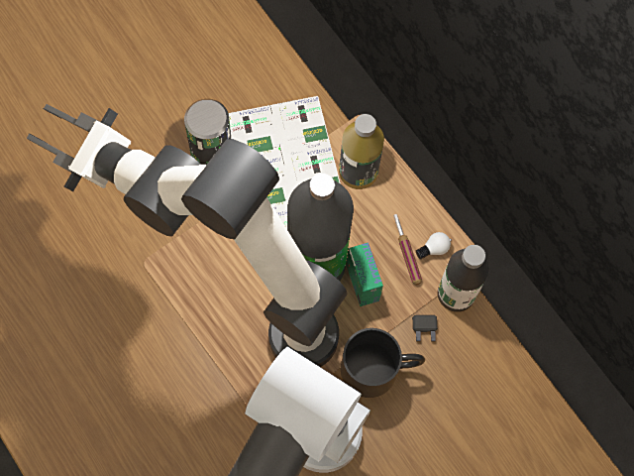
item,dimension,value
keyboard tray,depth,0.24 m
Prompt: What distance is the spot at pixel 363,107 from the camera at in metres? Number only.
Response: 2.6

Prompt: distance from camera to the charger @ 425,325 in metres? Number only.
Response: 1.7

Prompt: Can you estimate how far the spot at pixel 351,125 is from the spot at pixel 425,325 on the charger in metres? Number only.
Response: 0.3

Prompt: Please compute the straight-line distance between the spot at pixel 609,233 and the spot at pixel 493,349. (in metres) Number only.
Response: 0.5

